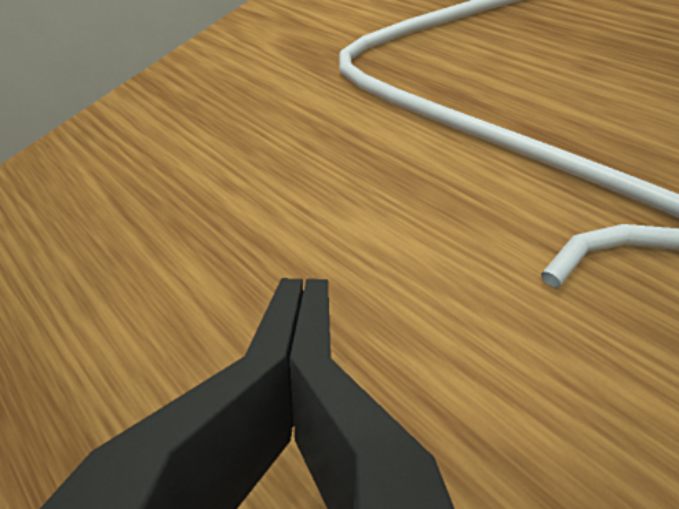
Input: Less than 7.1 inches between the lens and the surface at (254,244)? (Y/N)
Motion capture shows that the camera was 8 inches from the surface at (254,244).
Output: N.
